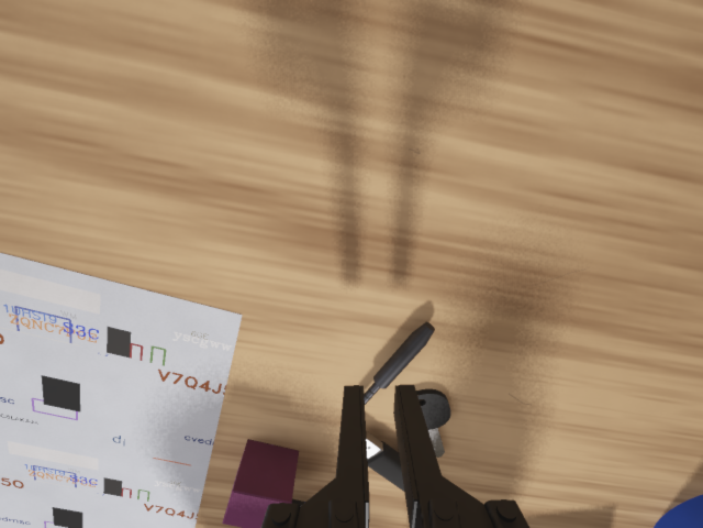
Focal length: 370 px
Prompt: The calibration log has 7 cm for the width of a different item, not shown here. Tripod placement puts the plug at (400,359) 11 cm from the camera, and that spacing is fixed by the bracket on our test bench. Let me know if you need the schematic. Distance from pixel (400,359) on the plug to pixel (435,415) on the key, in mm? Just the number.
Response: 30

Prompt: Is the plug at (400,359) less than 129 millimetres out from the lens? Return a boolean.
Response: true

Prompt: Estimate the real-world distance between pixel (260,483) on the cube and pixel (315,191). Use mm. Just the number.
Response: 96

